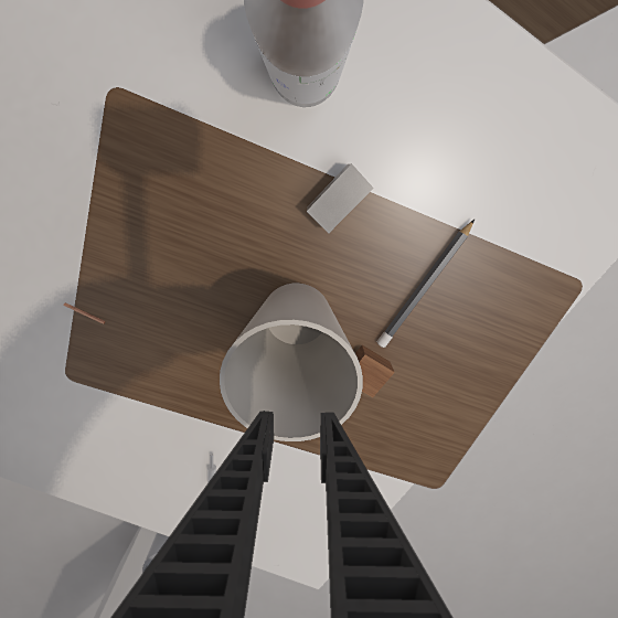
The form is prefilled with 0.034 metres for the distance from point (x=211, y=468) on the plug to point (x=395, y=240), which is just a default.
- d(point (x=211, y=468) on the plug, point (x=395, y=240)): 0.298 metres
